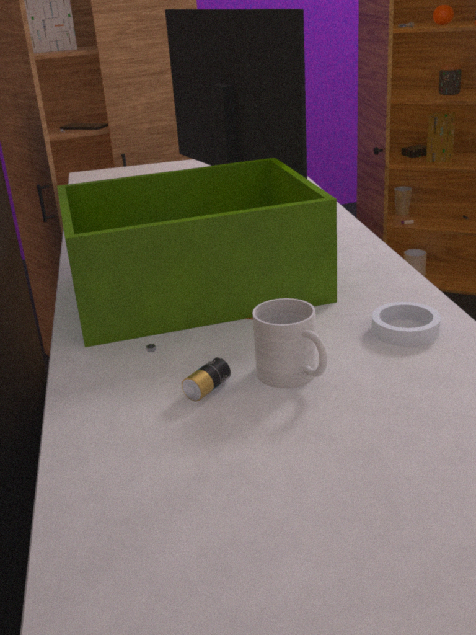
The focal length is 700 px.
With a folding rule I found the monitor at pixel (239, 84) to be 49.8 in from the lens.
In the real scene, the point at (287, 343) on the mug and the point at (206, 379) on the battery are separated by 3.9 in, point to point.
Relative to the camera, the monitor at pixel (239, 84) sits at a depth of 49.8 in.
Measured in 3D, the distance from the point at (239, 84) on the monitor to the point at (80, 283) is 22.3 in.
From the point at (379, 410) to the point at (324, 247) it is 11.4 in.
